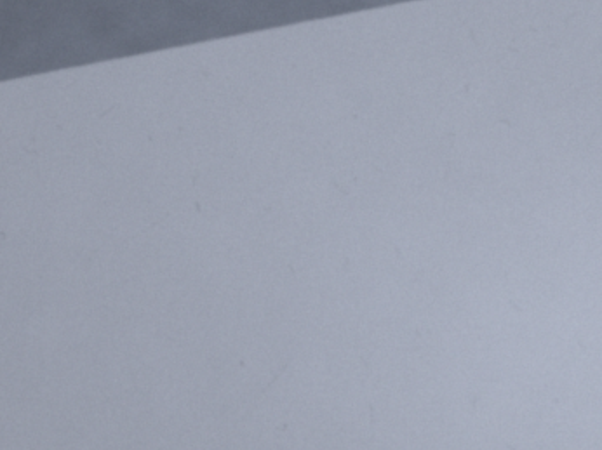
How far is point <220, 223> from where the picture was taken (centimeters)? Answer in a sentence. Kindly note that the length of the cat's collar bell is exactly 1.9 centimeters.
Point <220, 223> has a depth from the camera of 18.9 centimeters.
